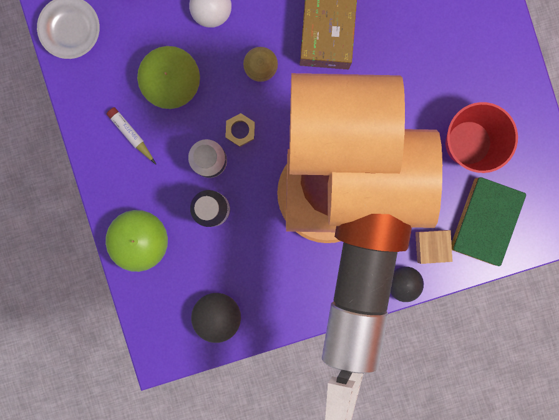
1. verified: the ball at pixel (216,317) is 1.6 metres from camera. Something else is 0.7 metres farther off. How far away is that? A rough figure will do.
2.3 metres
